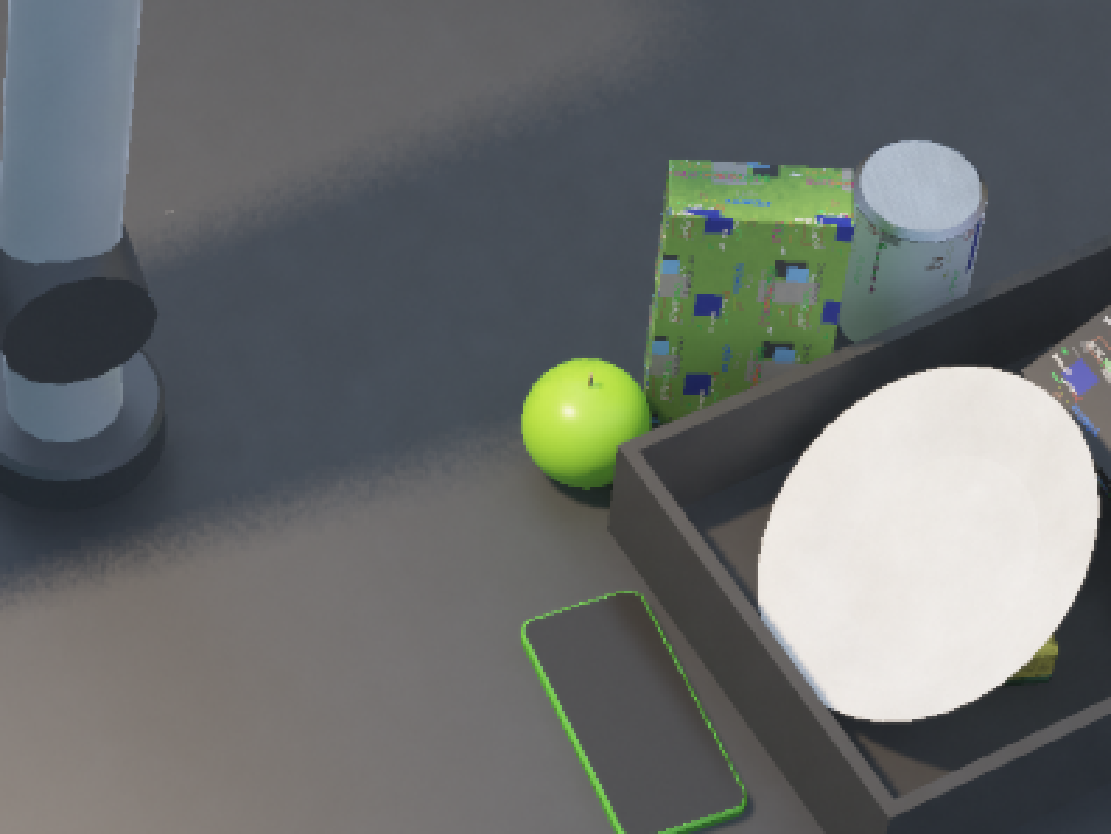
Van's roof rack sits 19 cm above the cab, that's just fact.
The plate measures 19 cm across.
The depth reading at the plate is 208 cm.
